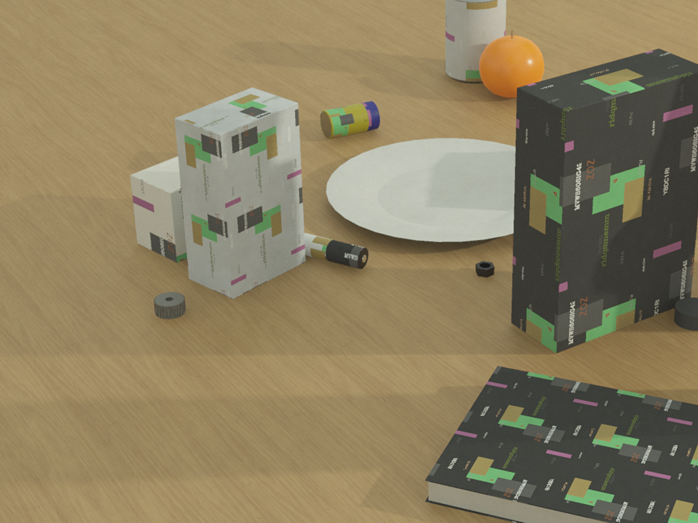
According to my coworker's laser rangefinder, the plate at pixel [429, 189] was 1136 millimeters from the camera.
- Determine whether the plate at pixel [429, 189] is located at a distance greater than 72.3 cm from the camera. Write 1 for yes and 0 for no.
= 1
